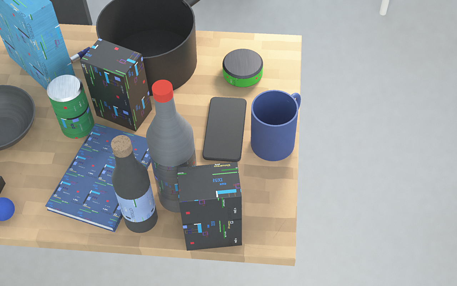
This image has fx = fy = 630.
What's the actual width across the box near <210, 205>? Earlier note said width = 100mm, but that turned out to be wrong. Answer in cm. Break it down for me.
Distance from the camera ≈ 97.6 cm
Endpoints: (179, 209), (241, 203)
Size in pixels = √((241 - 179)² + (209 - 203)²) = 62 px
Physical size = distance from the camera × size in pixels / focal length = 97.6 × 62 / 630 = 9.6 cm
